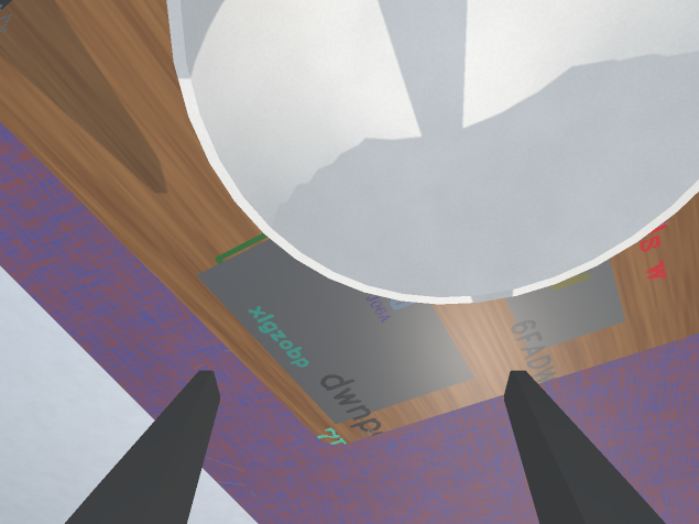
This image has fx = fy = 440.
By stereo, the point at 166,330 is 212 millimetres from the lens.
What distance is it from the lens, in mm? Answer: 212 mm.
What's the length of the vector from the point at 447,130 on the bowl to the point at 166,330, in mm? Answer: Roughly 159 mm.
